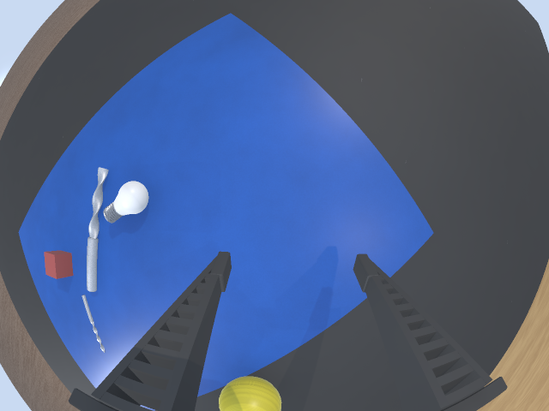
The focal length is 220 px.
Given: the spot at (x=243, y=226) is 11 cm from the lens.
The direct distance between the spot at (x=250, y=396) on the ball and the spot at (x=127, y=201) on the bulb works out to 11 cm.
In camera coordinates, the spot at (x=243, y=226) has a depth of 11 cm.
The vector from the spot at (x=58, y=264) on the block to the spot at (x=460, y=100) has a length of 31 cm.
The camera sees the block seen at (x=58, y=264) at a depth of 10 cm.
